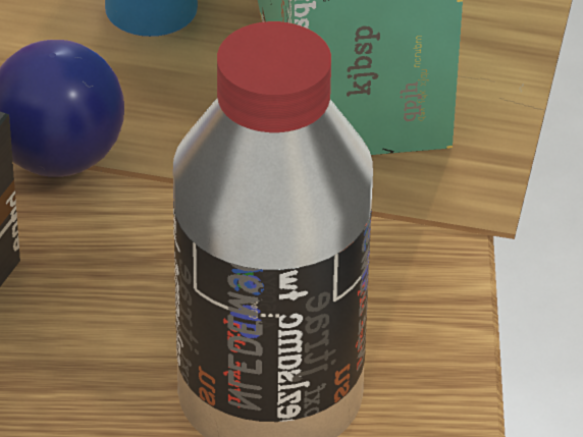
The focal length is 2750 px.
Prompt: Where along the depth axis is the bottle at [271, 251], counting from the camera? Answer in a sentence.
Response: The camera is 73 centimeters from the bottle at [271, 251].

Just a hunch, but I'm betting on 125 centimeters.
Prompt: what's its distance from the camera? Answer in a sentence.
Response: The depth is 73 centimeters.

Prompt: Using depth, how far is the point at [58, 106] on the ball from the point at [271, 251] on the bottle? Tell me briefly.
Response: Around 13.3 centimeters.

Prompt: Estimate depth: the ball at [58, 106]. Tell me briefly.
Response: 83.8 centimeters from the camera.

